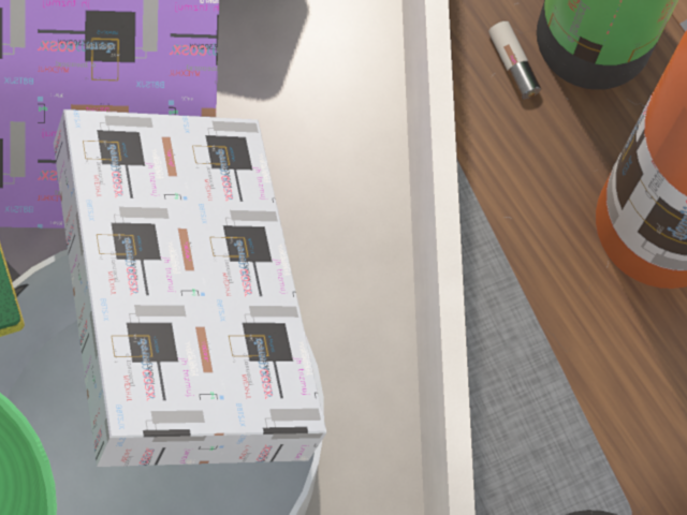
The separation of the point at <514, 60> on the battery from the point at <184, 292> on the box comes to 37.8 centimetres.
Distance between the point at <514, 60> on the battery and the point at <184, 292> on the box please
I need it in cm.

Going straight from the point at <514, 60> on the battery to the point at <184, 292> on the box covers 37.8 centimetres.

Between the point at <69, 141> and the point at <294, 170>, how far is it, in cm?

In the real scene, the point at <294, 170> and the point at <69, 141> are separated by 24.2 centimetres, point to point.

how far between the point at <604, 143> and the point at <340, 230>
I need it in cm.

Going straight from the point at <604, 143> to the point at <340, 230> covers 21.1 centimetres.

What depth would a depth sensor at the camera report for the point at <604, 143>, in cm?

The scene depth at the point at <604, 143> is 124.2 centimetres.

